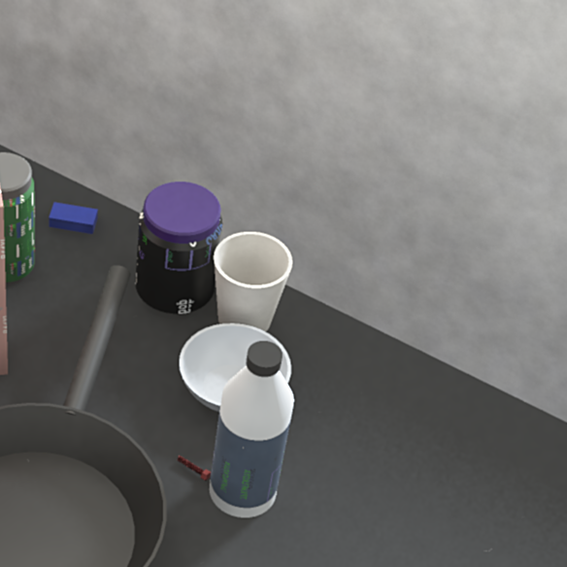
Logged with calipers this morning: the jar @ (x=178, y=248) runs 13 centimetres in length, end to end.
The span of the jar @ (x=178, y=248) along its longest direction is 13 centimetres.
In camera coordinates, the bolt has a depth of 148 centimetres.
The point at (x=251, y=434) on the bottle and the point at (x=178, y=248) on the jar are 25 centimetres apart.
